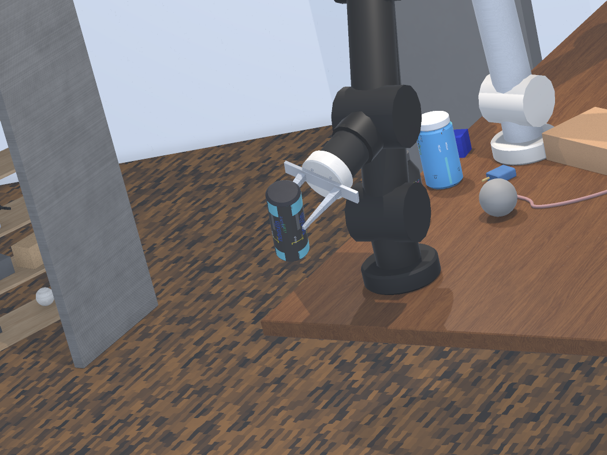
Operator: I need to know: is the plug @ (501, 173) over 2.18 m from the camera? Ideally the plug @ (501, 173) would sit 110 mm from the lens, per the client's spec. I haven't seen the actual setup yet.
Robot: Yes
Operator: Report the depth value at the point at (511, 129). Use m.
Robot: About 3.6 m
